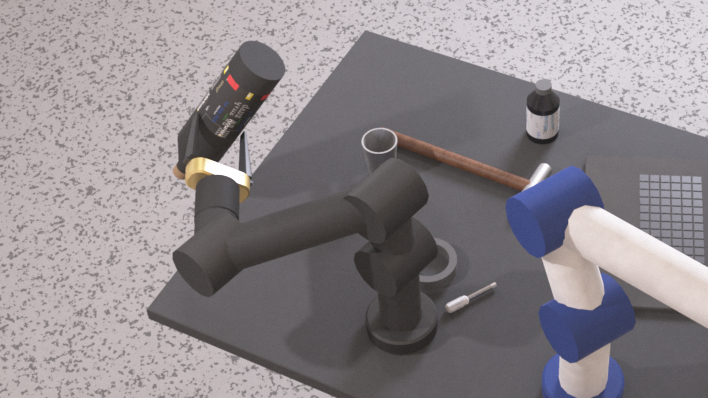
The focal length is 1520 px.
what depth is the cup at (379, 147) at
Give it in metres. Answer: 2.85 metres
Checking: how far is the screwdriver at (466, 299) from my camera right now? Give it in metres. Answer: 2.64 metres
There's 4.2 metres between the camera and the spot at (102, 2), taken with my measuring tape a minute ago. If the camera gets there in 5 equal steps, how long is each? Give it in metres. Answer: 0.84 metres
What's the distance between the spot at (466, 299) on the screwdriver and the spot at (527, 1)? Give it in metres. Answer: 1.7 metres
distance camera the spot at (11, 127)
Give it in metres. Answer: 3.9 metres
